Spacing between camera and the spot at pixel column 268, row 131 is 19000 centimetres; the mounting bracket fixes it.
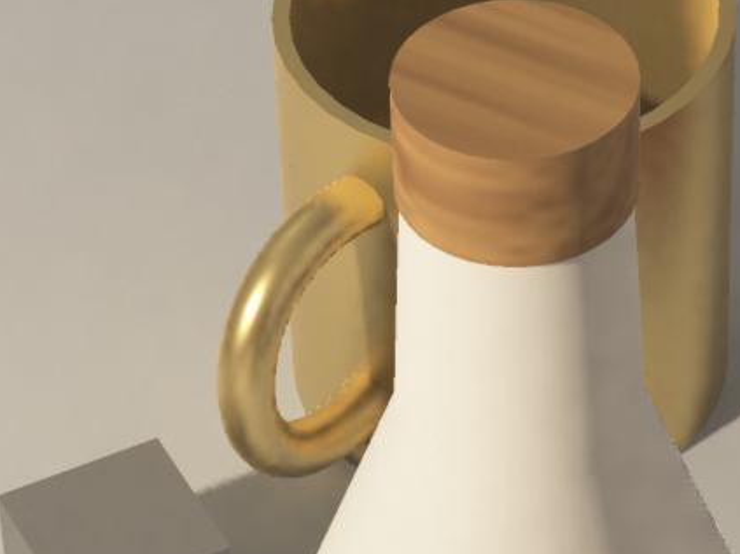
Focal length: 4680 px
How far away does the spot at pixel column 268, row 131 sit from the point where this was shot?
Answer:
19000 centimetres can't be right. It looks like about 90.8 centimetres.
